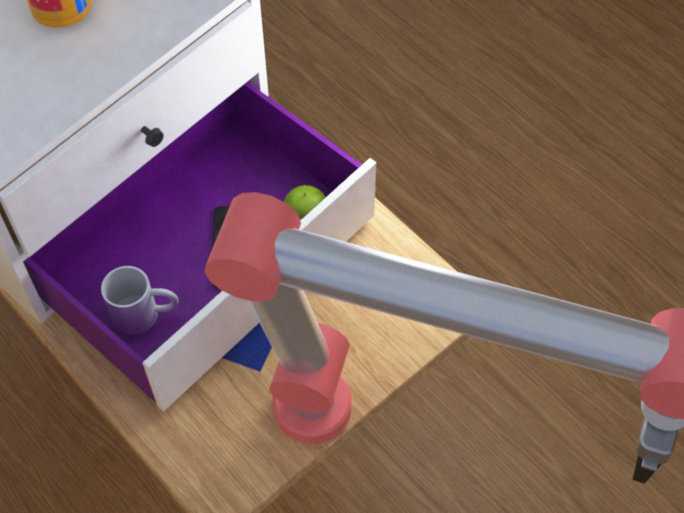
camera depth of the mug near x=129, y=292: 165 centimeters.
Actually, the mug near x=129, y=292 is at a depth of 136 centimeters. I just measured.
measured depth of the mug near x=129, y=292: 136 centimeters.
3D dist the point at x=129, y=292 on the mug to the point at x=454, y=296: 51 centimeters.
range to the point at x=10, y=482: 180 centimeters.
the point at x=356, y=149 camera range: 214 centimeters.
